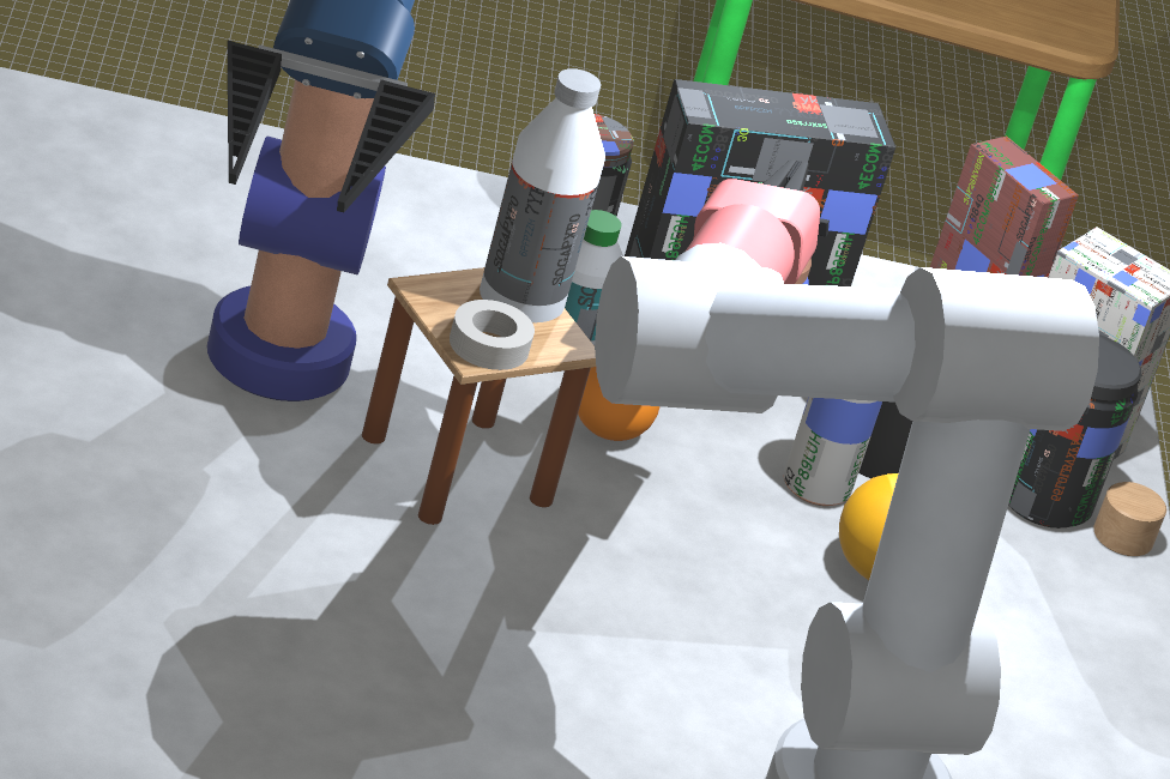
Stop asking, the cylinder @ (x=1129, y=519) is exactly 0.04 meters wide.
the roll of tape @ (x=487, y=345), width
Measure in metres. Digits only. 0.05
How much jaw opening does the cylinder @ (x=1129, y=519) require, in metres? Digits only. 0.04
